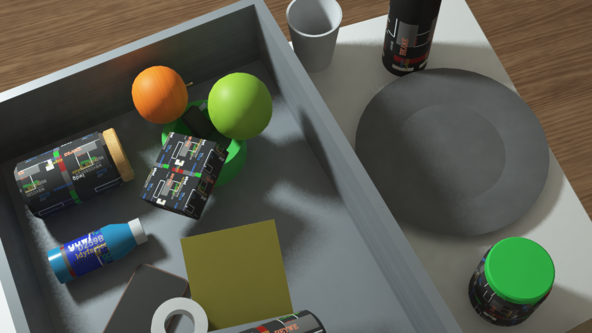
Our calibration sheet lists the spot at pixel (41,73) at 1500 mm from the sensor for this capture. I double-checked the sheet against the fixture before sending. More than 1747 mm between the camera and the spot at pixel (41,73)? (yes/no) No.
